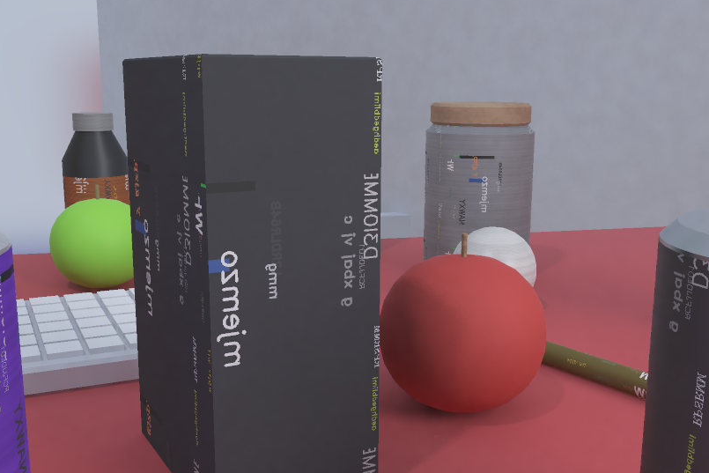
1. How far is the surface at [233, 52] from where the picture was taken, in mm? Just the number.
4241
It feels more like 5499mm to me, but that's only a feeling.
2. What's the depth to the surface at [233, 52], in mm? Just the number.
4241
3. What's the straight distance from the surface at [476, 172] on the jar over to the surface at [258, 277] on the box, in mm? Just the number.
337
